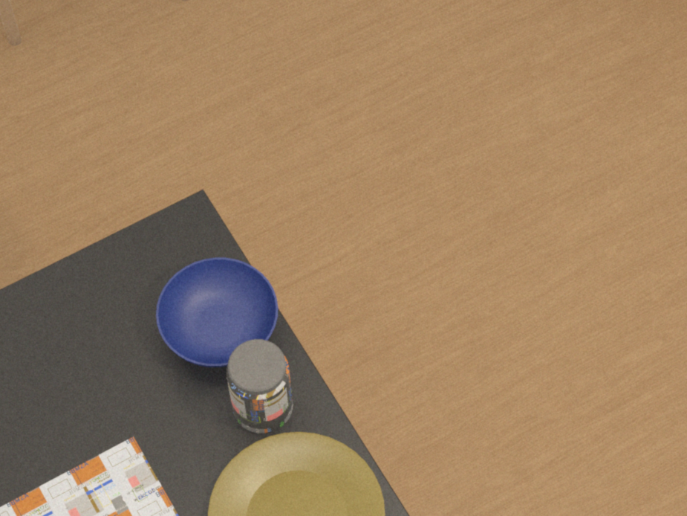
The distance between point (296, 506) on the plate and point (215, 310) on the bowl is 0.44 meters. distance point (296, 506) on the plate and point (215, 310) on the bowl 0.44 meters
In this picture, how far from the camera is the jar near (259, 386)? Approx. 3.23 meters
